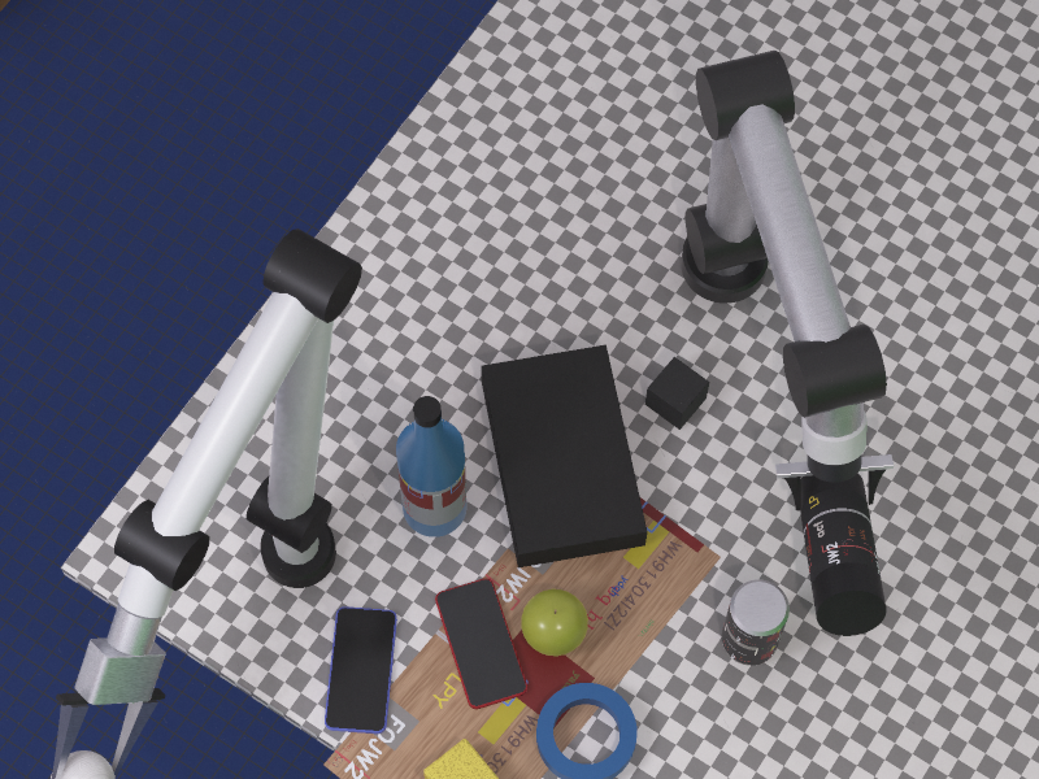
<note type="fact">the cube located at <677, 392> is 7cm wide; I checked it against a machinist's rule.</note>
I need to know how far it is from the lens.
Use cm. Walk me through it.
True span ≈ 7.0 cm (as stated)
Edges: (657, 378), (697, 408)
Apparent span = √((697 - 657)² + (408 - 378)²) = 50 px
Focal length ≈ 2360 px
Depth = focal length × true span / apparent span = 2360 × 7.0 / 50 = 330.4 cm
